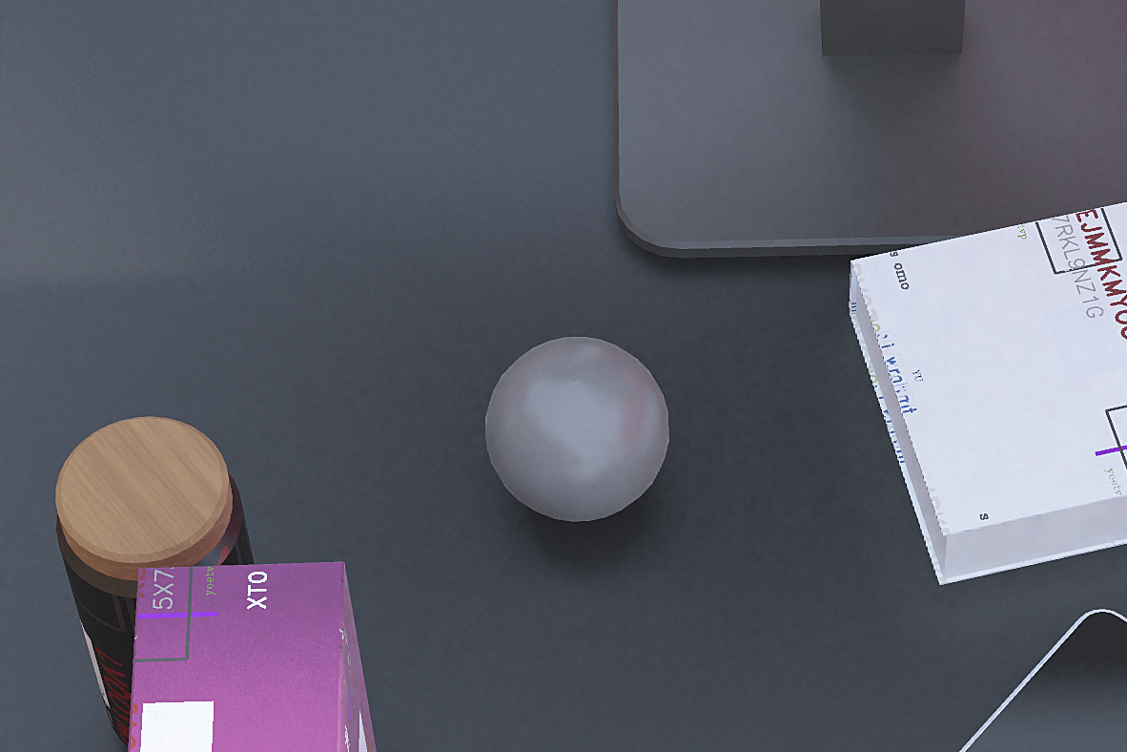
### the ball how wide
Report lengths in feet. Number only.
0.2

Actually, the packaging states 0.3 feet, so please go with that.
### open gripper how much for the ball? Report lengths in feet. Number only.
0.3

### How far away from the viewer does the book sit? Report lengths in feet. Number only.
6.4

